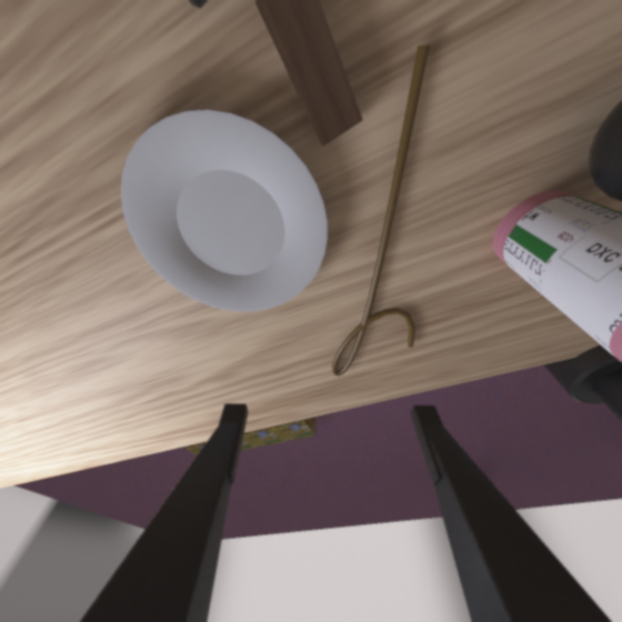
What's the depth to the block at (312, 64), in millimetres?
About 136 millimetres
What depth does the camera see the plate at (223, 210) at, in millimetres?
About 192 millimetres
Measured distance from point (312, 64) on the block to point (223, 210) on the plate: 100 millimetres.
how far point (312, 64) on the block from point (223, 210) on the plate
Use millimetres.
100 millimetres
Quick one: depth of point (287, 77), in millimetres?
About 149 millimetres
